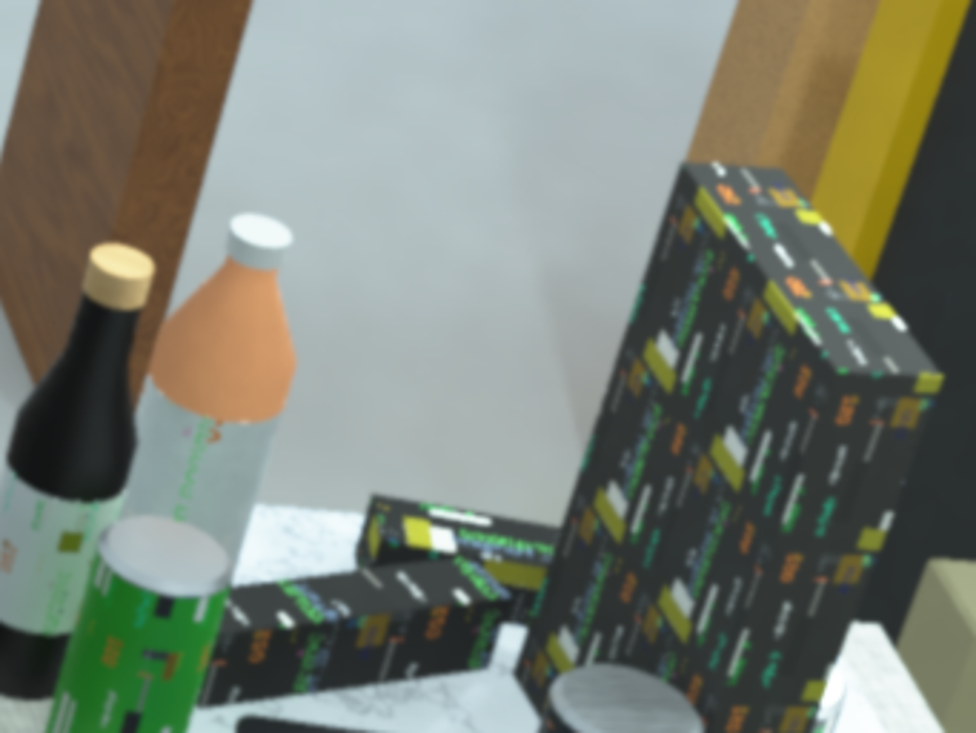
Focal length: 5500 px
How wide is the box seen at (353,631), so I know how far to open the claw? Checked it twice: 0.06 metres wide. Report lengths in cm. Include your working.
Physical span = 6.0 cm (from the question)
So the width is 6.0 cm.
